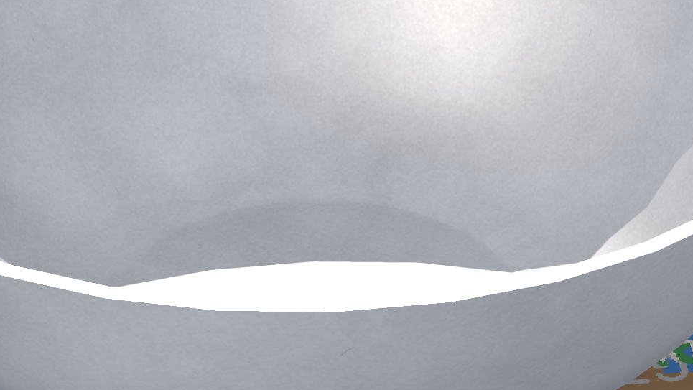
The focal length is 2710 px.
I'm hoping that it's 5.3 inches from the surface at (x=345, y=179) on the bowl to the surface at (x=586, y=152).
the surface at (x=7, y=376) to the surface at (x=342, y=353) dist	2.4 inches
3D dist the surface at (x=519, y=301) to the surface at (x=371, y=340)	0.9 inches
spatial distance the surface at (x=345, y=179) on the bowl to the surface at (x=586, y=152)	1.9 inches
